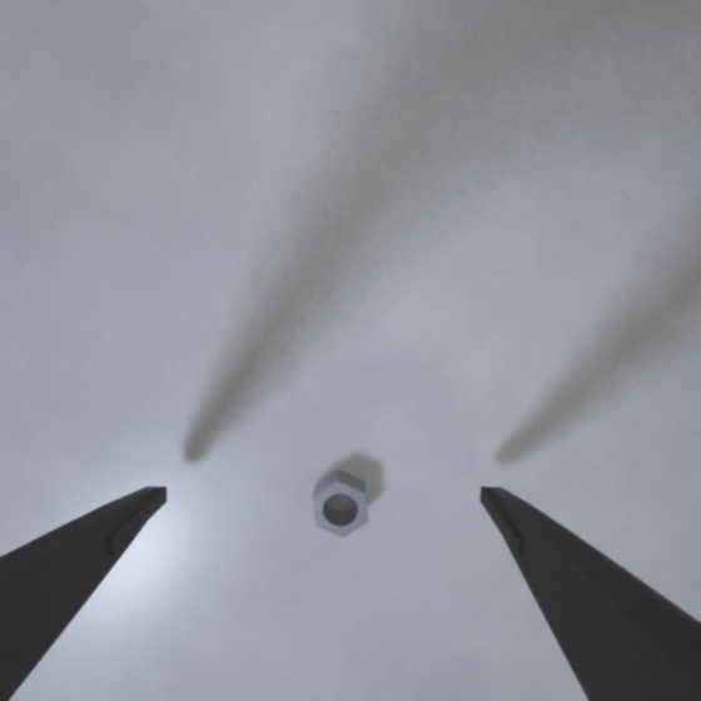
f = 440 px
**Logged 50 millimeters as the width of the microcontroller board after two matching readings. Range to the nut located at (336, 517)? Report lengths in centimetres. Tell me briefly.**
13.7 centimeters, roughly.

